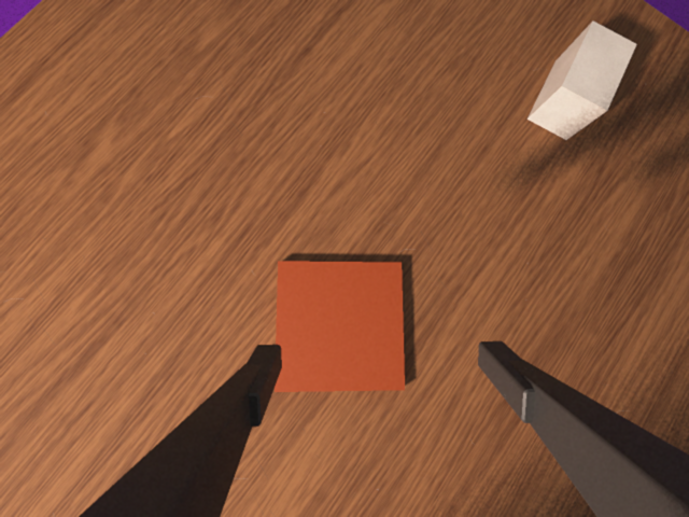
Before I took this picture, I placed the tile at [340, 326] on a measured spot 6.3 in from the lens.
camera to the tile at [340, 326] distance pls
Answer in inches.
6.3 in
